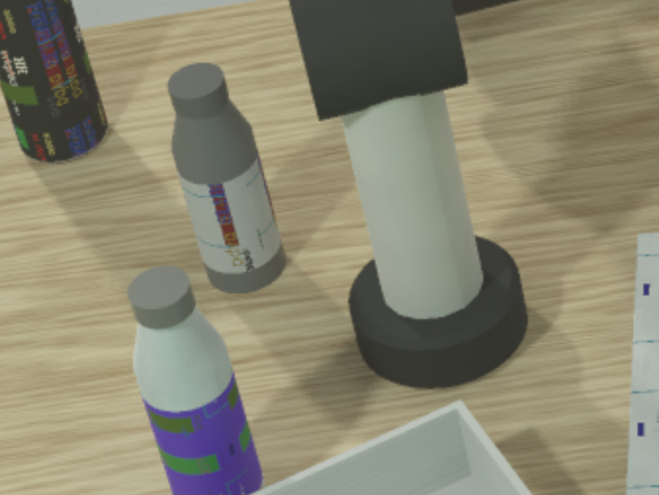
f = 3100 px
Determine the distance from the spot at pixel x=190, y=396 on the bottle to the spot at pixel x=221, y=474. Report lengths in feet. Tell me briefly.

About 0.2 feet, straight-line.

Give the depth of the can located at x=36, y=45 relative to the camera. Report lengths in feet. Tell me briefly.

Approximately 5.6 feet.

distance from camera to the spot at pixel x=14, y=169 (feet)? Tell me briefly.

5.8 feet.

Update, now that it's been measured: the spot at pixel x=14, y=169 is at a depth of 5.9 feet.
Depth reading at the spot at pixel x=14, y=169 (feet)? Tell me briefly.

5.9 feet.

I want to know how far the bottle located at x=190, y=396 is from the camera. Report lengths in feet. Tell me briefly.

It's 4.8 feet away.

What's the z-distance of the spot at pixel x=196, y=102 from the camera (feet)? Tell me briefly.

The depth is 5.2 feet.

